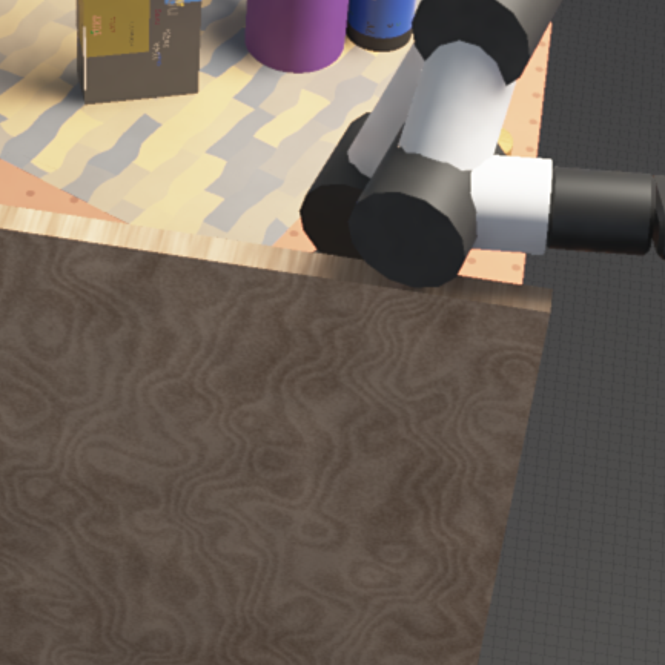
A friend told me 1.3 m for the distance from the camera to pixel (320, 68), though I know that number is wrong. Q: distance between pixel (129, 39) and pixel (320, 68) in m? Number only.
0.17
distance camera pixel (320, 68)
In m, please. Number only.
1.66
